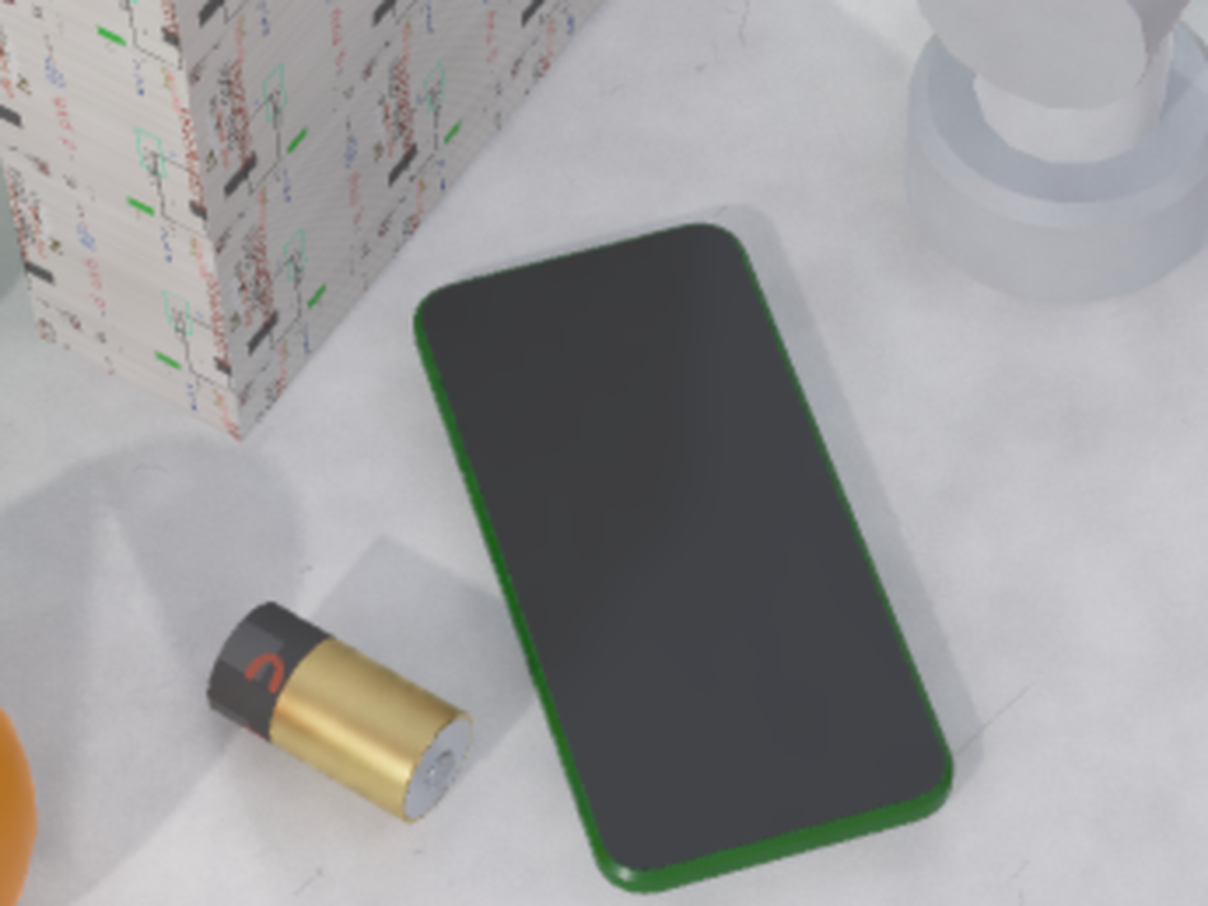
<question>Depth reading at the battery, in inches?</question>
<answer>34.7 inches</answer>
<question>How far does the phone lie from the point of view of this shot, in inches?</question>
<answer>36.2 inches</answer>
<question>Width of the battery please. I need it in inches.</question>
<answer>1 inch</answer>
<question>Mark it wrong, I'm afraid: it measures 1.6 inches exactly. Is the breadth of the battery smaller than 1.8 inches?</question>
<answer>yep</answer>
